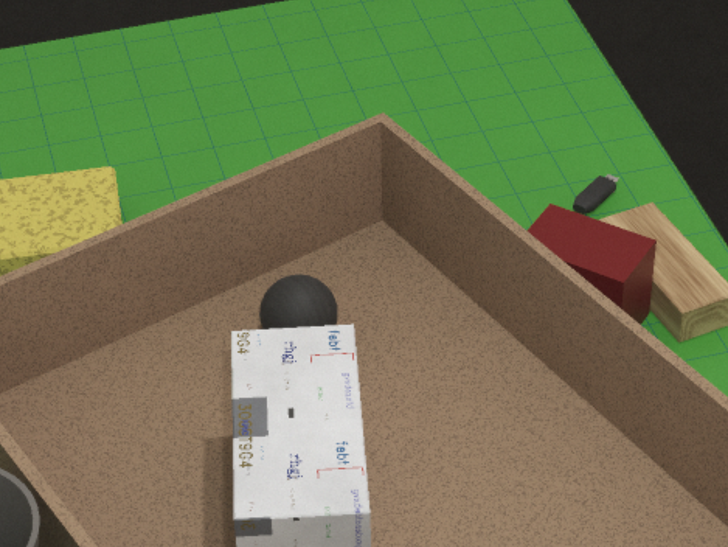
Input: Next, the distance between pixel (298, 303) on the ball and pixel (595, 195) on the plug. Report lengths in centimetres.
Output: 21.9
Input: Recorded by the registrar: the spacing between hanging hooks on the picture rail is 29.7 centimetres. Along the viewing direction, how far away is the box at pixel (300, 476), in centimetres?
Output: 90.3
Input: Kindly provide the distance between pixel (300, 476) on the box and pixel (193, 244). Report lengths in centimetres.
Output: 21.9
